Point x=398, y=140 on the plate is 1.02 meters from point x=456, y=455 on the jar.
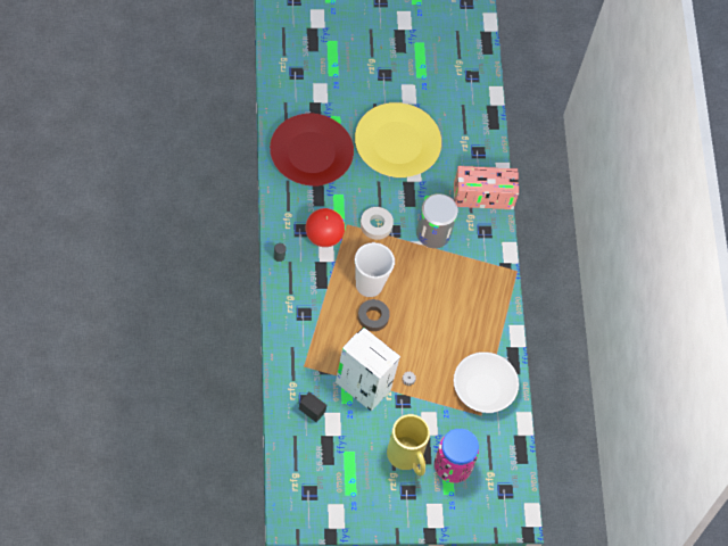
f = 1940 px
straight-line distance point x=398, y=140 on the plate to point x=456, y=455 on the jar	1.02 meters
